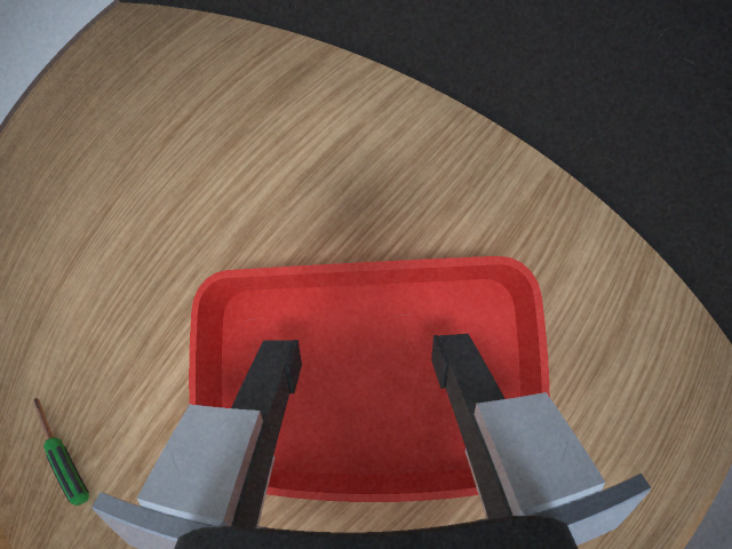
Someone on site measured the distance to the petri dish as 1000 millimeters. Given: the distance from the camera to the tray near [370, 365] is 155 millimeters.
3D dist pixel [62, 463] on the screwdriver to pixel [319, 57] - 384 millimeters
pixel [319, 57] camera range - 222 millimeters
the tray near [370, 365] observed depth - 155 millimeters
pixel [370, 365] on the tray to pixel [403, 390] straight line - 21 millimeters
